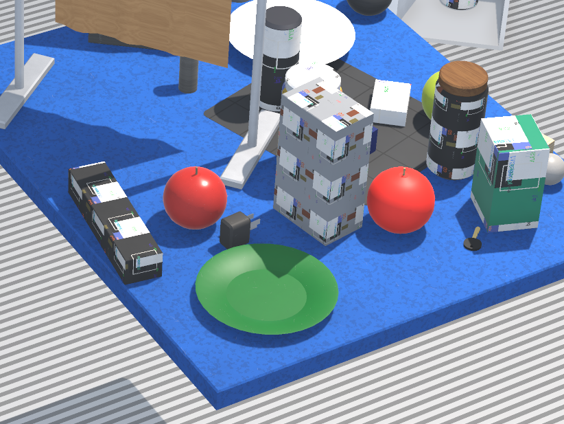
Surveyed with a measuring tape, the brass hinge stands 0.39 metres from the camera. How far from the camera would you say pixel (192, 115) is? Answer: The depth at pixel (192, 115) is 3.16 metres.
